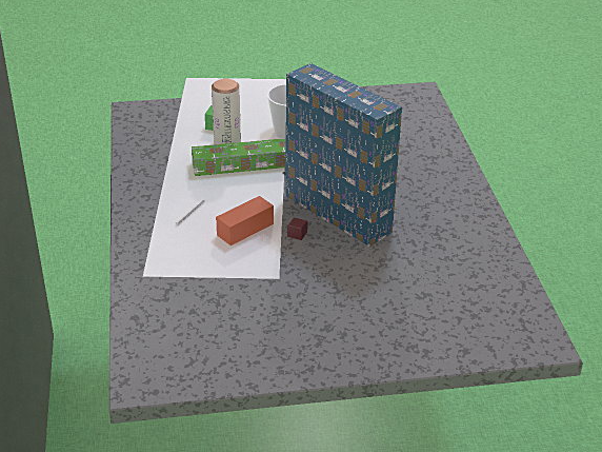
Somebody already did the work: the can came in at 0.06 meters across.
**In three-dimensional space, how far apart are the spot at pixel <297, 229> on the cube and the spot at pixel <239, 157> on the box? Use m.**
0.28 meters

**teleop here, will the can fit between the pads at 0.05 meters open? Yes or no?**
no

